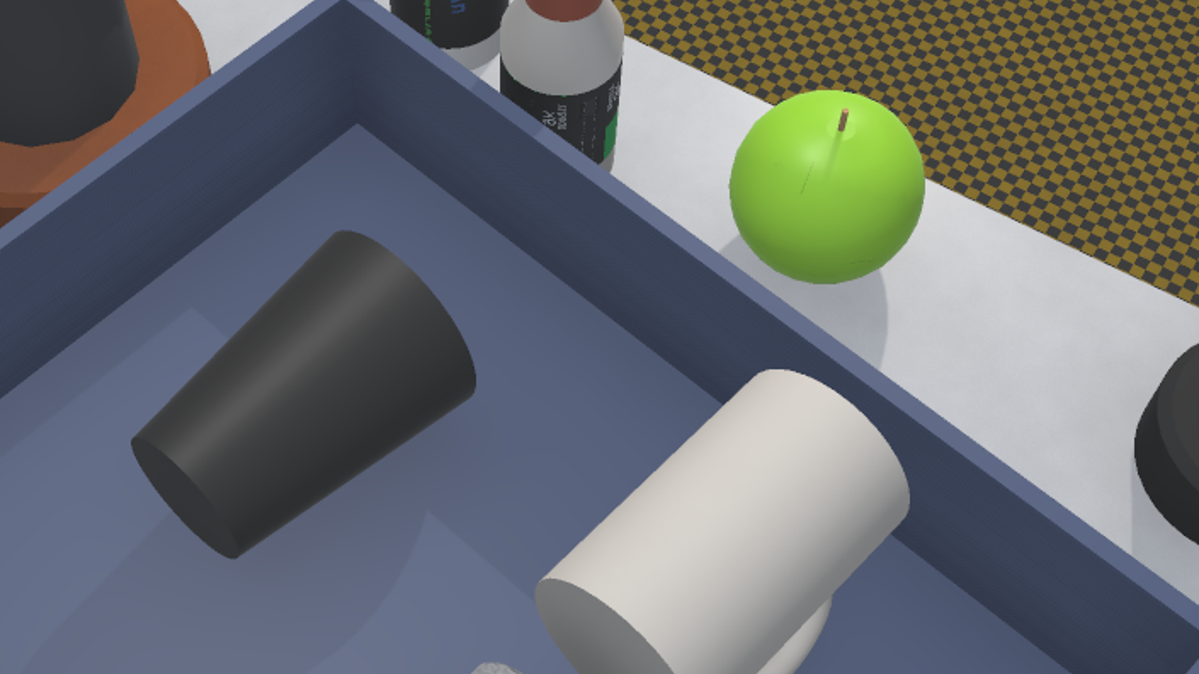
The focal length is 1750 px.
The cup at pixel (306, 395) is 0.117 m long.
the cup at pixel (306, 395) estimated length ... 0.117 m.
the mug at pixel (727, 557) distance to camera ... 0.522 m.
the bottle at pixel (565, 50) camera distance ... 0.645 m.
